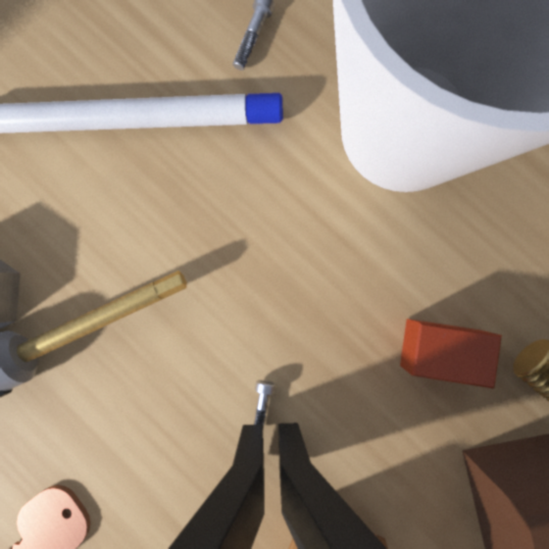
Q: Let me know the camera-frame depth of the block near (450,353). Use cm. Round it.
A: Around 14 centimeters
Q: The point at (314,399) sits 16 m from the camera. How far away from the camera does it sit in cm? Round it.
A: Roughly 16 centimeters. The 16 m figure must have the wrong number or unit.
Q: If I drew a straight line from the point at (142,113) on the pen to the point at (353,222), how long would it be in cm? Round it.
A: Around 9 centimeters
